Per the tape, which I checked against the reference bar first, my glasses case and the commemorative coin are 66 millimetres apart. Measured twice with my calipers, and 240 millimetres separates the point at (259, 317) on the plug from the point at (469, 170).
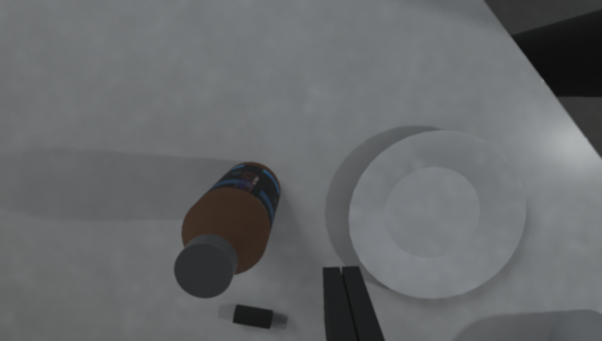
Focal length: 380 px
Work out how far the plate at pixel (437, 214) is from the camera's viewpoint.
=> approximately 352 millimetres
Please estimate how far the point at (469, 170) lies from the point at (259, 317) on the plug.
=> 240 millimetres
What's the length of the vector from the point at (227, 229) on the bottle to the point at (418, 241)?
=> approximately 212 millimetres
